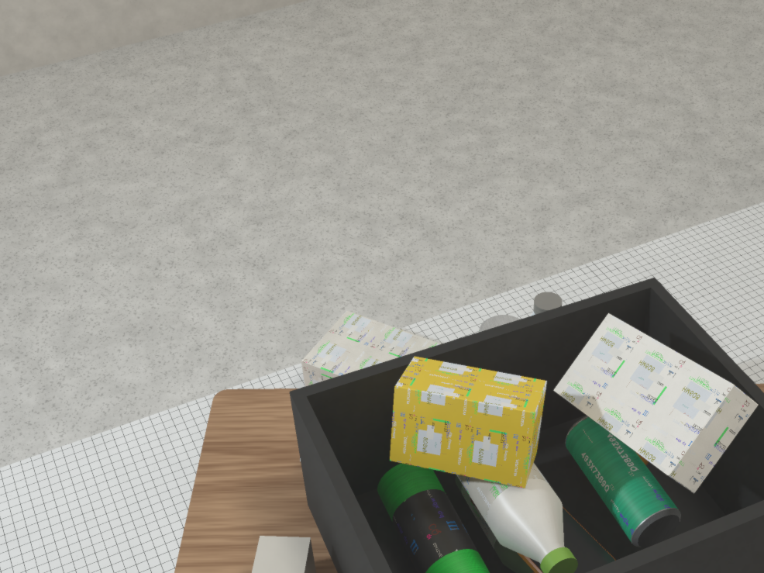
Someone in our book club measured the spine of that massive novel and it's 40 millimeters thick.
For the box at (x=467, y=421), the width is 130 millimeters.
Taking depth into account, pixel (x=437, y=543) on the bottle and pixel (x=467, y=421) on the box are 137 millimeters apart.
